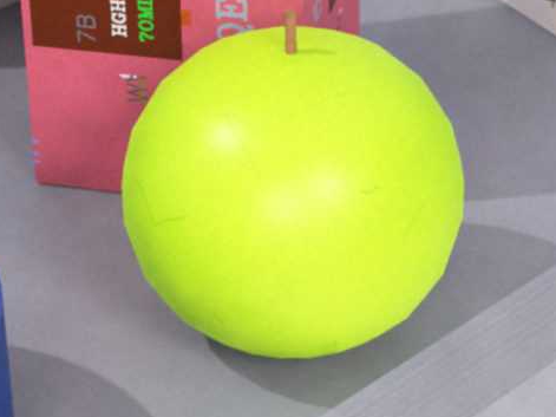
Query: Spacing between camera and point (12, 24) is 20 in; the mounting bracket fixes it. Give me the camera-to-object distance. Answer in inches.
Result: 20
